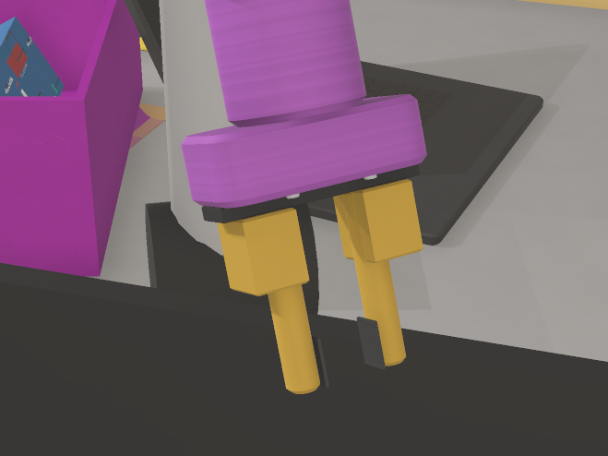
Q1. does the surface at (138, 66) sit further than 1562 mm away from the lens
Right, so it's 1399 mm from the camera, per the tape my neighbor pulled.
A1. No

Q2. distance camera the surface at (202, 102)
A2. 804 mm

